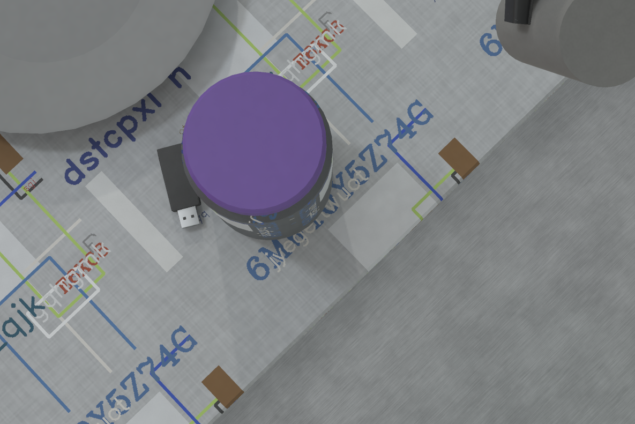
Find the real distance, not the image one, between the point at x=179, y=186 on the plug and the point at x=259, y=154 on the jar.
14.1 cm
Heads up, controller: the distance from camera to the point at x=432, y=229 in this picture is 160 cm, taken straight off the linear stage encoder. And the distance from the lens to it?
160 cm
